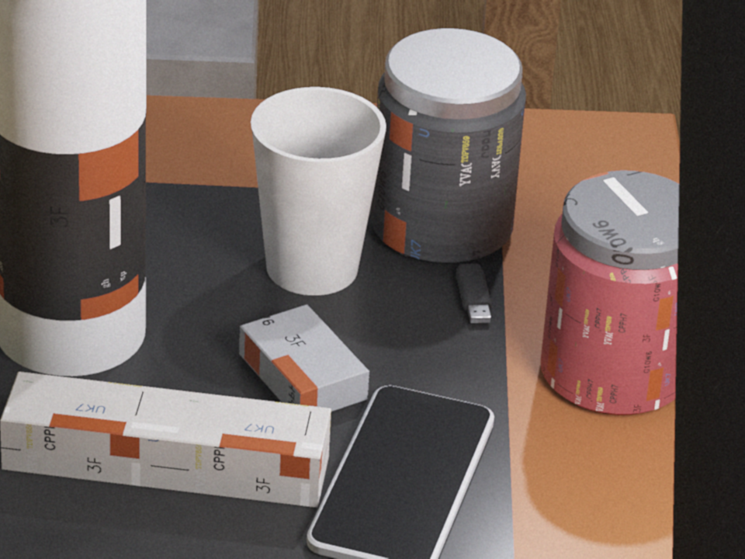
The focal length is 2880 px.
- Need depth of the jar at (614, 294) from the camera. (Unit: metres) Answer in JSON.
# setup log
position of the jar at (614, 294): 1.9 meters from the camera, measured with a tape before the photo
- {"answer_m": 1.9}
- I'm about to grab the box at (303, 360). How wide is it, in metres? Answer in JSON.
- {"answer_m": 0.06}
